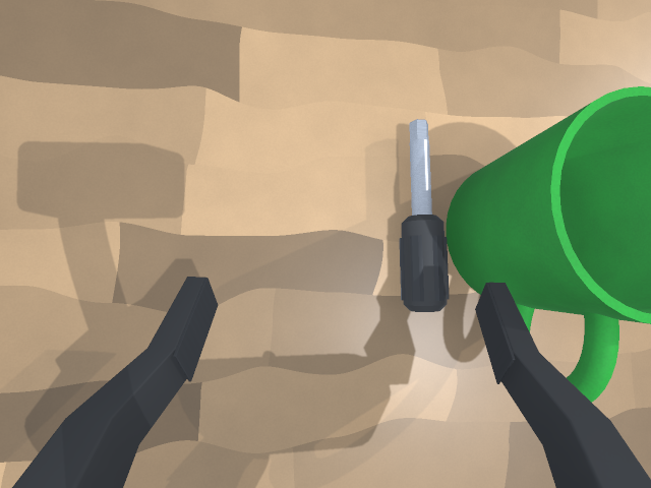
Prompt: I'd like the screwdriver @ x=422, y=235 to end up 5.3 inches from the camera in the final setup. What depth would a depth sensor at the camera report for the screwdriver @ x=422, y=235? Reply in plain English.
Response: Depth: 6.2 inches.

